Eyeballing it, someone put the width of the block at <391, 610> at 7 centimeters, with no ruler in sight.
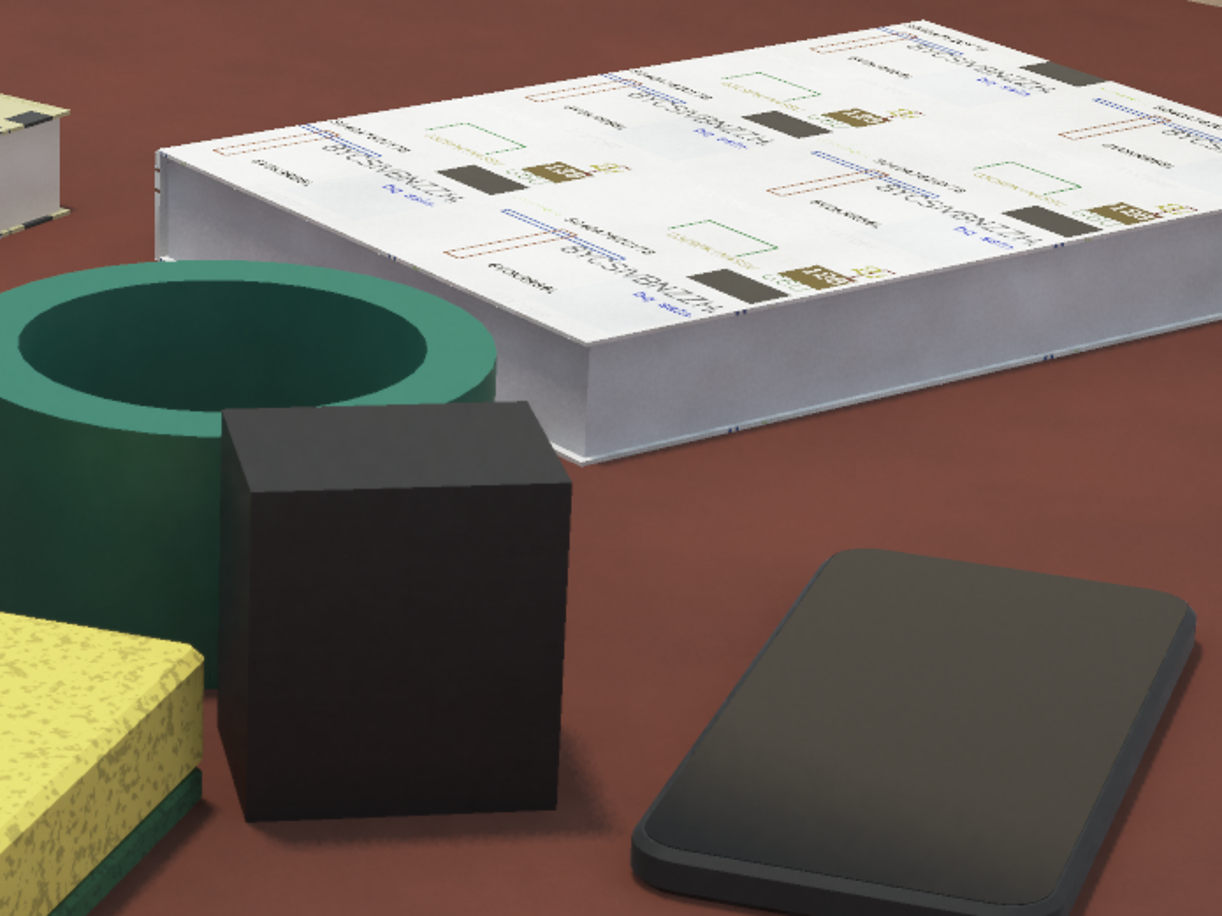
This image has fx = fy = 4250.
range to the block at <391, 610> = 70 centimeters
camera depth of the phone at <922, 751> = 72 centimeters
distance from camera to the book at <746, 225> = 94 centimeters
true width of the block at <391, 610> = 6 centimeters
